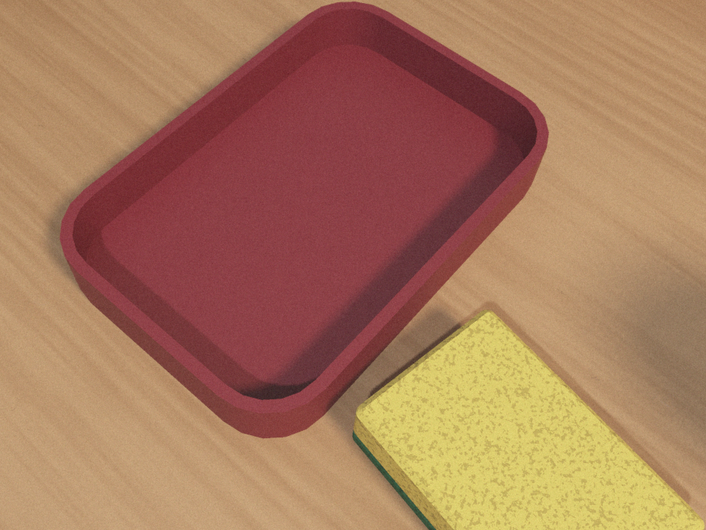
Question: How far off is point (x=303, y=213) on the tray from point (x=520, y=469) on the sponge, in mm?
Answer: 126

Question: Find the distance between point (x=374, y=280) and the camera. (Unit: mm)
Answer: 299

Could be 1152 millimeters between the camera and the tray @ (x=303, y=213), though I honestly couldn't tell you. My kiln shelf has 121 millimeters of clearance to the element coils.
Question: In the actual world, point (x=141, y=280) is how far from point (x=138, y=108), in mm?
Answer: 85

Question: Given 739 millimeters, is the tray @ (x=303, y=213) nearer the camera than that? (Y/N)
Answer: Y

